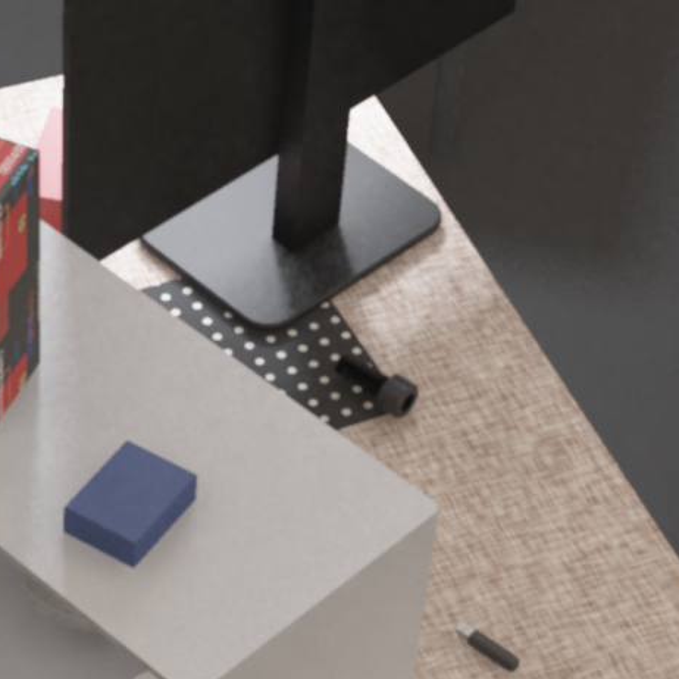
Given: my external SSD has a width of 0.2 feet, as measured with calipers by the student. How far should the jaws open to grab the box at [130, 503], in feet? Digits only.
0.3
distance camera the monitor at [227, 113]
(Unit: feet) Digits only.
7.6
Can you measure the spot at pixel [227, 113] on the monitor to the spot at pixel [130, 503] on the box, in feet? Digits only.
1.6
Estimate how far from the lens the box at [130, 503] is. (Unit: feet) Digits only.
6.4
